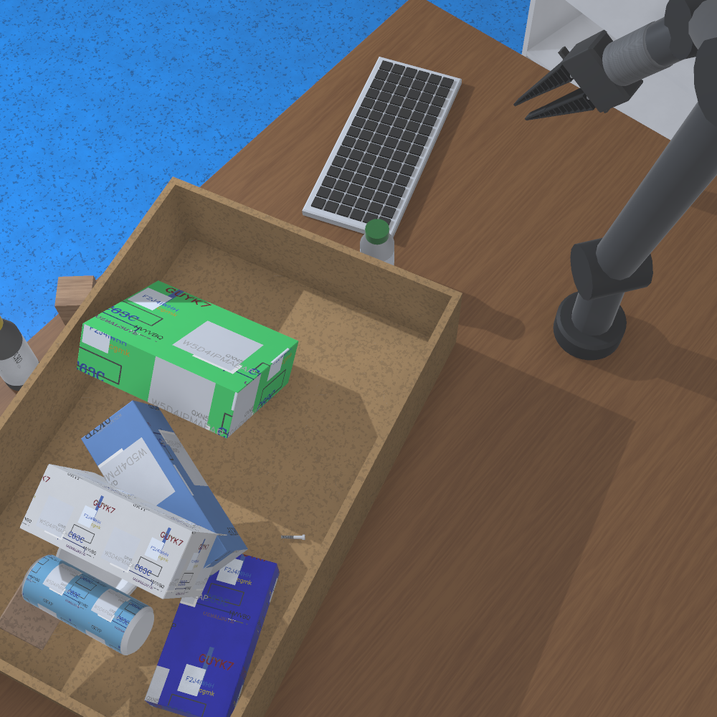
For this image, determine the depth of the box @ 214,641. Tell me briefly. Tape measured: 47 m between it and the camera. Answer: I think there's been a mix-up: it looks like 1.106 m, not 47 m.
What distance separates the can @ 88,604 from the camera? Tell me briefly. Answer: Depth: 1.032 m.
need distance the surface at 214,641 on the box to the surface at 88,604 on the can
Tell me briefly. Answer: ~0.149 m
